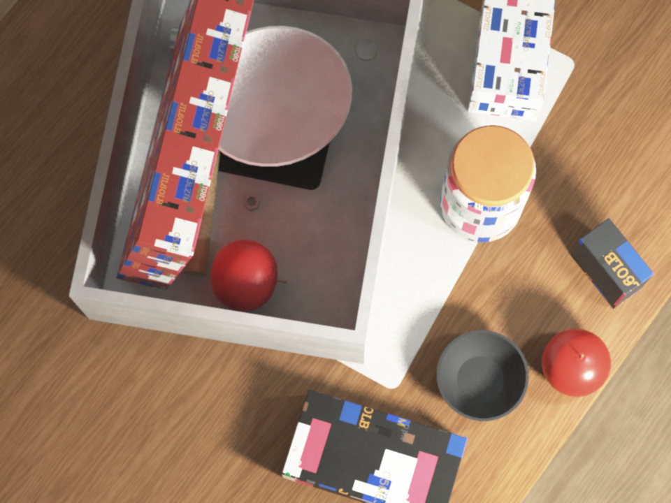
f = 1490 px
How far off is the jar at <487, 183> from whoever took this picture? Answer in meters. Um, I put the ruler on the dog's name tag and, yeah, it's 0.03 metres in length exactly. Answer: 1.49 metres
